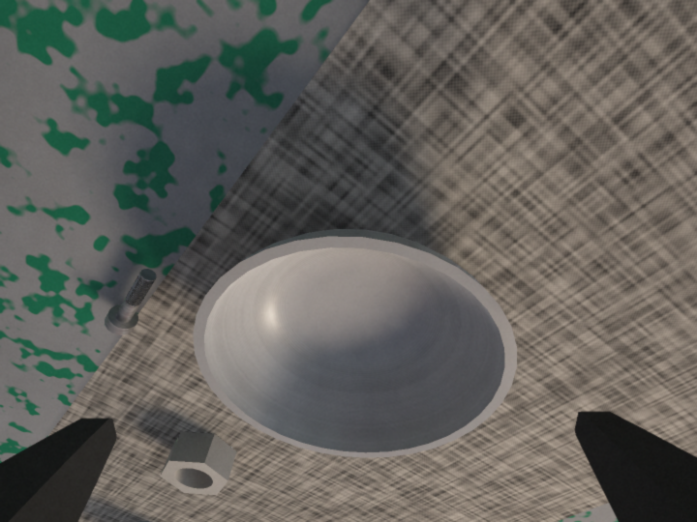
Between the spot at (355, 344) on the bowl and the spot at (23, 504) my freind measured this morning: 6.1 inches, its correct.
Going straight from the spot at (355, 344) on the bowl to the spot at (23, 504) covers 6.1 inches.
